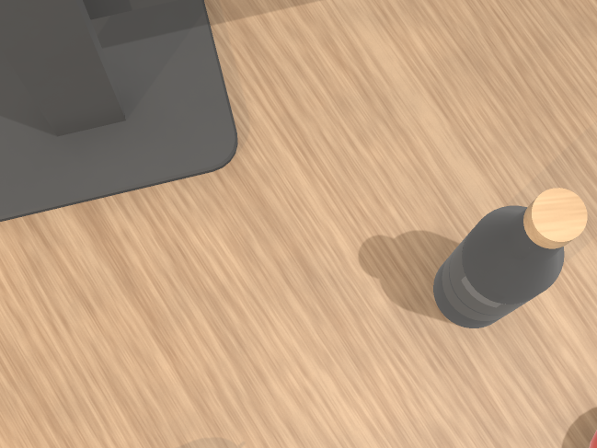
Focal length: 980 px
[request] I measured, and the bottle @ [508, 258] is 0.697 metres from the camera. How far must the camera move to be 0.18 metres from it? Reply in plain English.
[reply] That would be 0.517 metres.
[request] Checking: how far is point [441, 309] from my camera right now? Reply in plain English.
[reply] It's 0.888 metres away.
